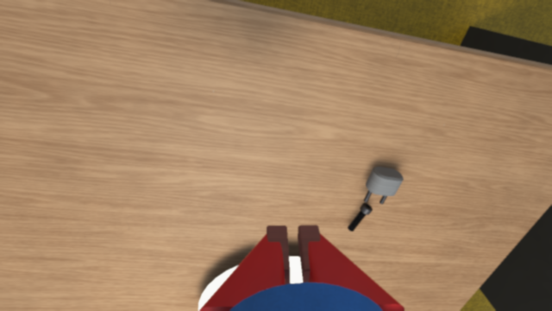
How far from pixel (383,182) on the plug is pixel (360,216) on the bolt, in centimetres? 5.8cm
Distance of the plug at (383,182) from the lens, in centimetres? 29.4cm
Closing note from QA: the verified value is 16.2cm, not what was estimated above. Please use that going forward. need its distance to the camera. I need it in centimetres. 16.2cm
